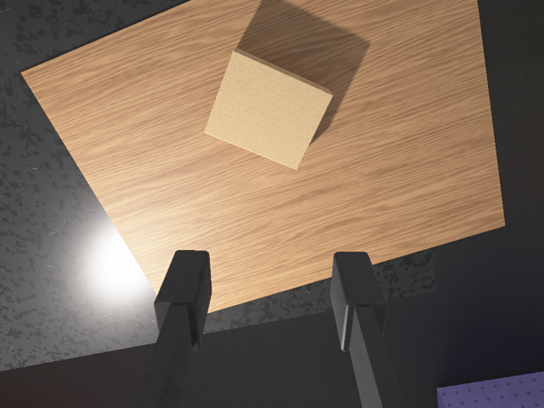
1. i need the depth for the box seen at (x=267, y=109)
351 mm
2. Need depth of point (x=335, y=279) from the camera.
119 mm
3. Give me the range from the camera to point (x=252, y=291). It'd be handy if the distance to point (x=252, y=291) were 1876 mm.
478 mm
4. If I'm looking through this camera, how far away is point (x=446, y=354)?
1424 mm
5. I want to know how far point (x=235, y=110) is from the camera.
352 mm
